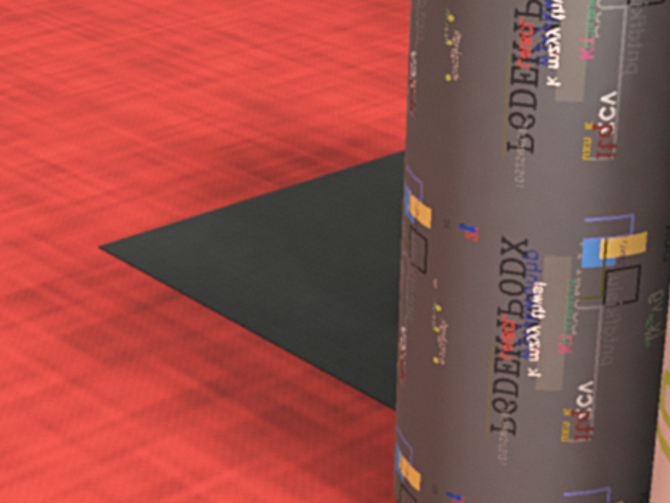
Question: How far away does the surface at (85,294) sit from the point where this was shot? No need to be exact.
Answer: 45cm

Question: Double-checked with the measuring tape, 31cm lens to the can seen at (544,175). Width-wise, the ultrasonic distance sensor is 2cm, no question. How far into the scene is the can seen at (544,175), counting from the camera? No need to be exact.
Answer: 31cm

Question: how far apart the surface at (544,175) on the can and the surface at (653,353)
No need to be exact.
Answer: 4cm

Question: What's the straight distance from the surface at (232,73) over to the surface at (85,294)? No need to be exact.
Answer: 17cm

